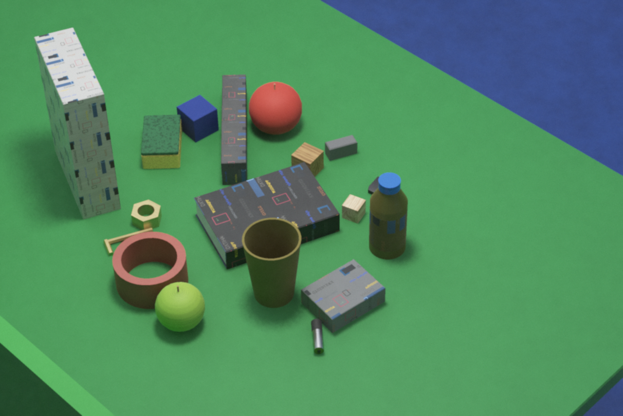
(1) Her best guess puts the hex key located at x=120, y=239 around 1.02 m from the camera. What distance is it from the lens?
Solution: around 2.03 m
